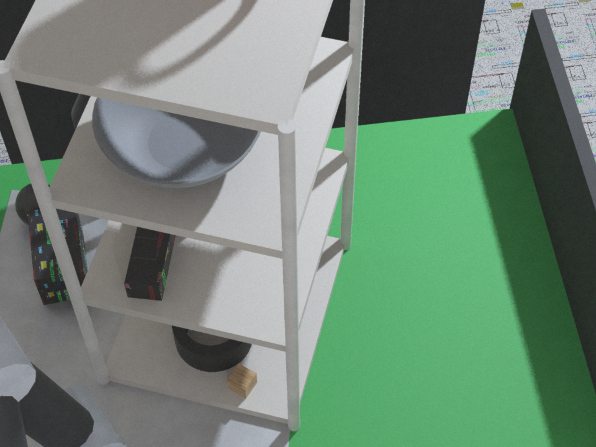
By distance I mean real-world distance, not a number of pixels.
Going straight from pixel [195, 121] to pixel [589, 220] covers 56.3 centimetres.
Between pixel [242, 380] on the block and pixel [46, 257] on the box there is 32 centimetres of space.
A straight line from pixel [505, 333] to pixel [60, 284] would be 61.2 centimetres long.
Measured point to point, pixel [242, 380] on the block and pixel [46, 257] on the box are 32 centimetres apart.
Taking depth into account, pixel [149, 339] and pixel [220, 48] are 64.6 centimetres apart.
